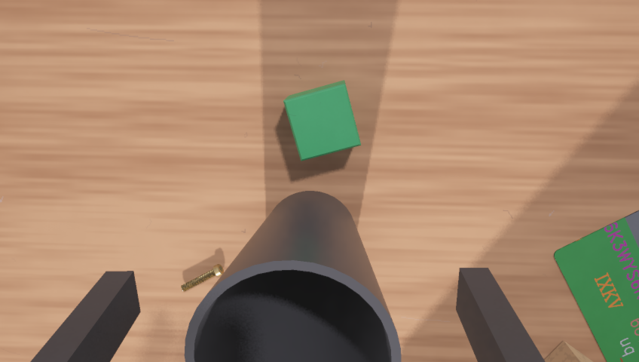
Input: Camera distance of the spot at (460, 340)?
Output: around 10.5 inches
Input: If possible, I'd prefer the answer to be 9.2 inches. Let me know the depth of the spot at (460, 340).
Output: around 10.5 inches
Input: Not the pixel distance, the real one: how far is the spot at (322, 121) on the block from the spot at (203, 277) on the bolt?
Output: around 4.4 inches
